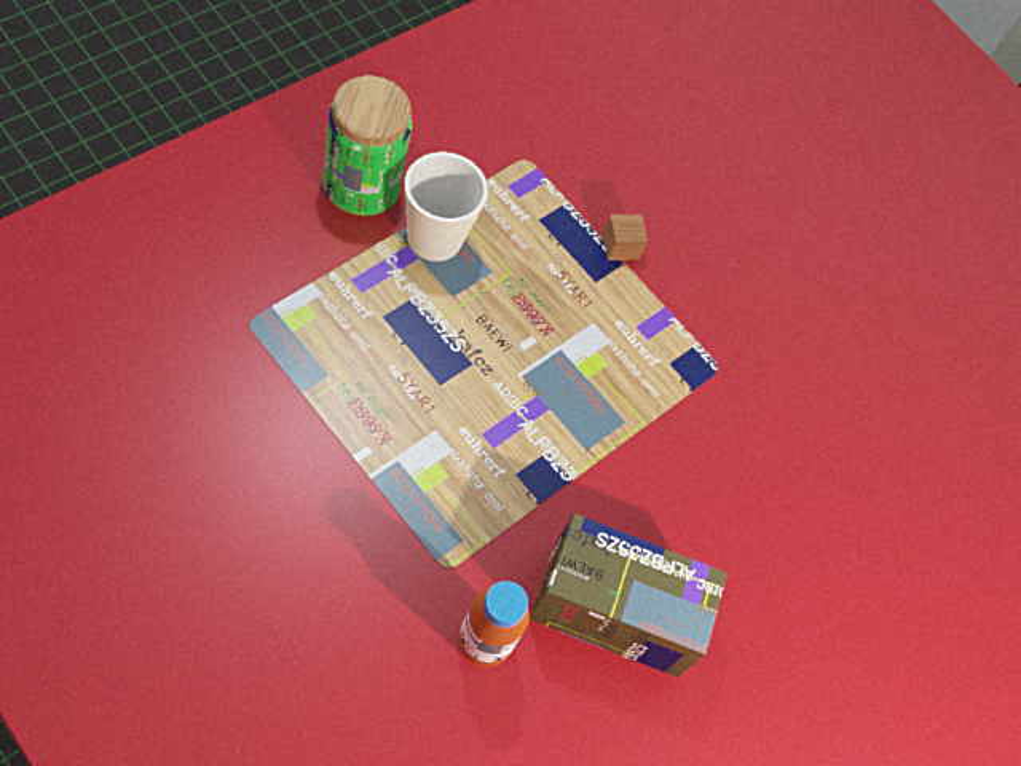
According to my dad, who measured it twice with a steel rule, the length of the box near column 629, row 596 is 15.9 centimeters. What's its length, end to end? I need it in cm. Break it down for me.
True size ≈ 15.9 cm, as given
So the length is 15.9 cm.
